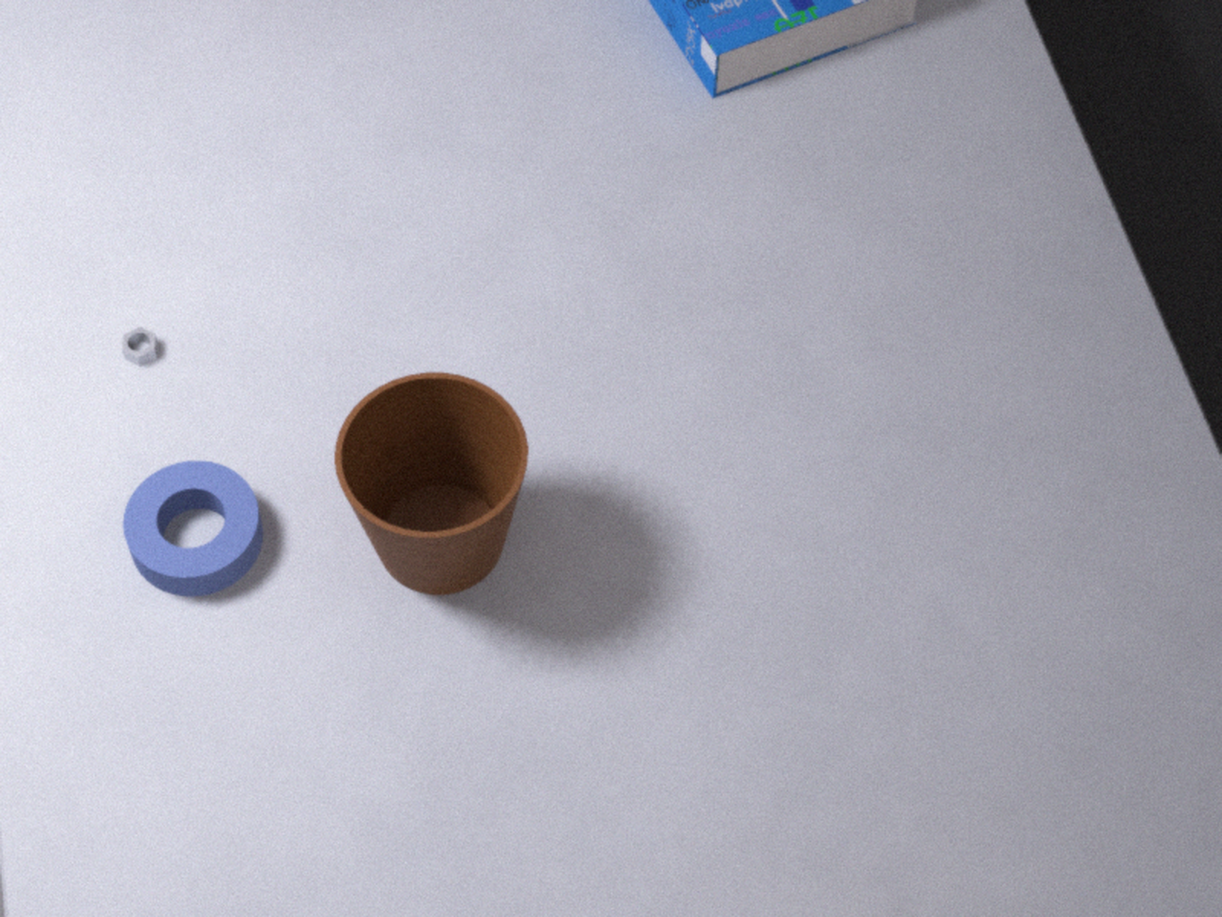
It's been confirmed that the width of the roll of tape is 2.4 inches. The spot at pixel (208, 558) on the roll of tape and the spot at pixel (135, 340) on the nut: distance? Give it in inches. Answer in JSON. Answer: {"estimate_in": 5.6}
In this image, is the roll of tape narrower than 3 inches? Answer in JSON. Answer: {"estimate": true}
